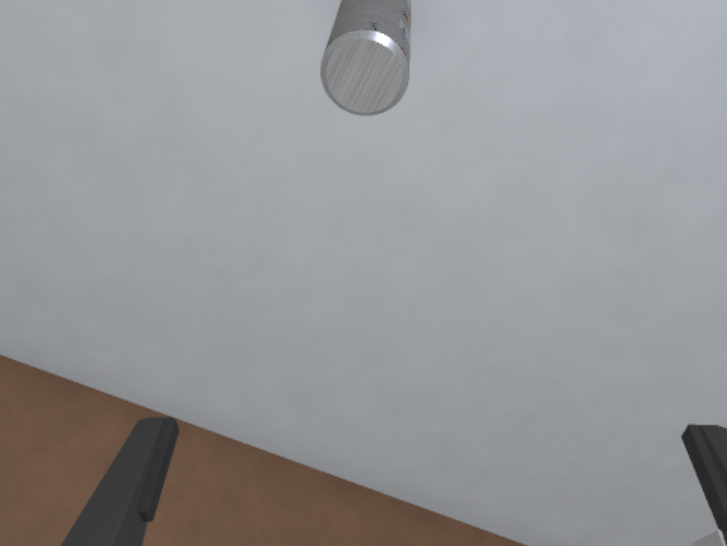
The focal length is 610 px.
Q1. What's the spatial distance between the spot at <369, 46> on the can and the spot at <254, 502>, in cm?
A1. 62.6

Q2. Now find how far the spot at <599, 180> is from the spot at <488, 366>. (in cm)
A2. 26.1

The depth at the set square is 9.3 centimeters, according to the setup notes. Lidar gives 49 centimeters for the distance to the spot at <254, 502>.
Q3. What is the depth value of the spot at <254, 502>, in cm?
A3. 49

